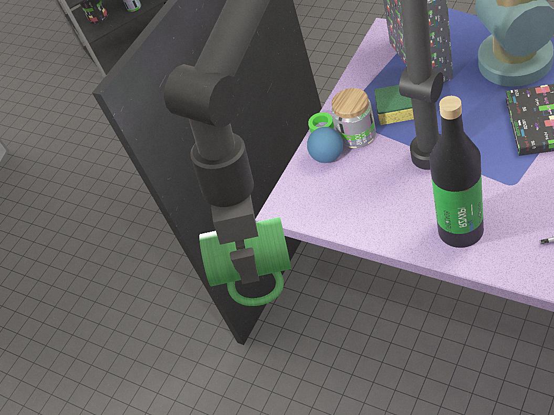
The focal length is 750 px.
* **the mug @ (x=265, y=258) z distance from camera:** 91 centimeters
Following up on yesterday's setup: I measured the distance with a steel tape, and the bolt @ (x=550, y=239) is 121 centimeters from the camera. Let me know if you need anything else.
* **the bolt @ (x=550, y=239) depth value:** 121 centimeters
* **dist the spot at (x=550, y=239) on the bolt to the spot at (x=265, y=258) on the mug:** 55 centimeters
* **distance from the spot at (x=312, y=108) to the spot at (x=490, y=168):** 73 centimeters
